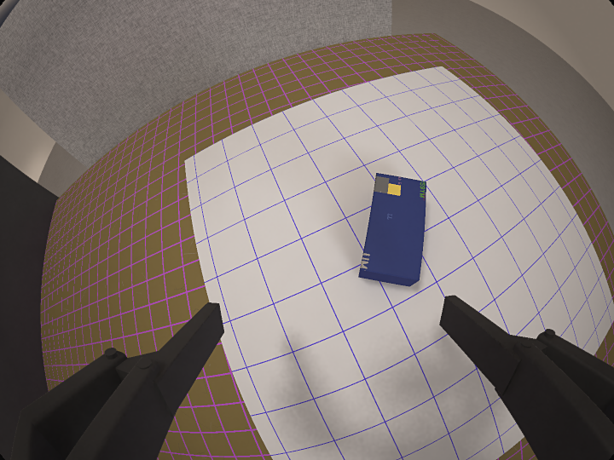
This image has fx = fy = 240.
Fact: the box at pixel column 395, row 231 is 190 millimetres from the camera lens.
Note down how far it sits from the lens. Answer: 190 millimetres
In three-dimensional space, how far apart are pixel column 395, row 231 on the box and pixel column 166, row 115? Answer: 492 millimetres
